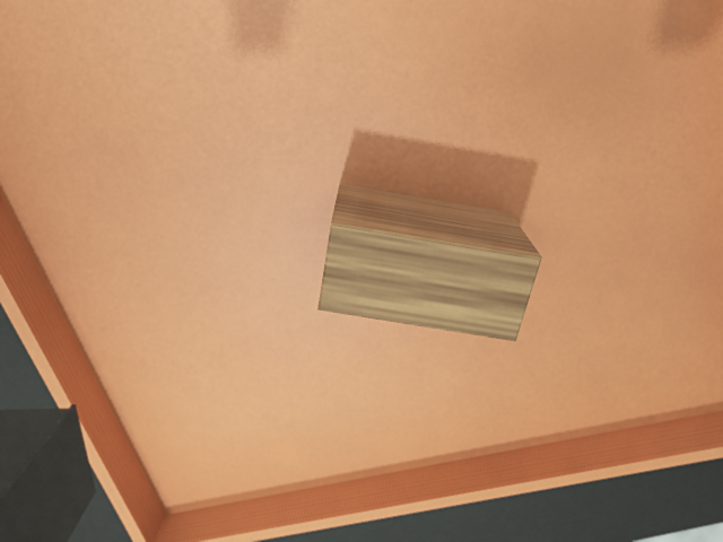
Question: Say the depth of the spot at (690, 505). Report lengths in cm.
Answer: 27 cm.

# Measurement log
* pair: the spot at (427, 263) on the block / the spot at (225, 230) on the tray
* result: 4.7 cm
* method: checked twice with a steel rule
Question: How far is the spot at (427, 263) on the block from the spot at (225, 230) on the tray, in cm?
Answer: 4.7 cm.

